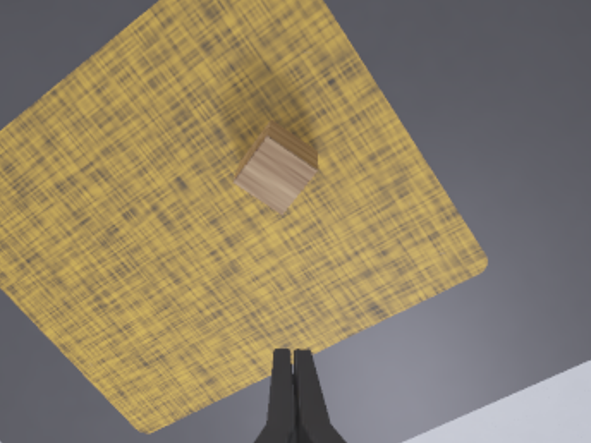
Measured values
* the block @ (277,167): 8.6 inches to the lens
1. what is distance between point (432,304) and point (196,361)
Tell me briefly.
I get 5.3 inches.
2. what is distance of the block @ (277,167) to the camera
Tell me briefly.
From what you told me, 8.6 inches.
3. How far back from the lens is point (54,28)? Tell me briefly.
Depth: 8.6 inches.
